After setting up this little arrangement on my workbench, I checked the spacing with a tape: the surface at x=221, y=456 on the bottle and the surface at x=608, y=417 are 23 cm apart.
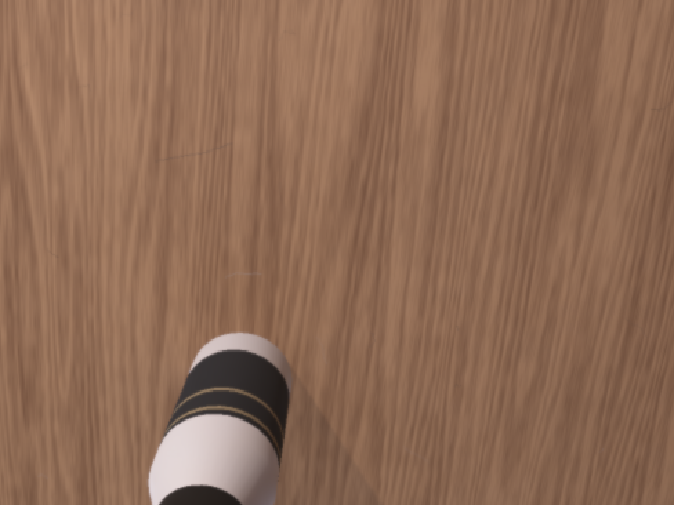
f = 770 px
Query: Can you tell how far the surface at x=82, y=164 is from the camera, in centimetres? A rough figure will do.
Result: 39
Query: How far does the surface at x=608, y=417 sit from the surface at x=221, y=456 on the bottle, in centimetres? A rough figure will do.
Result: 23
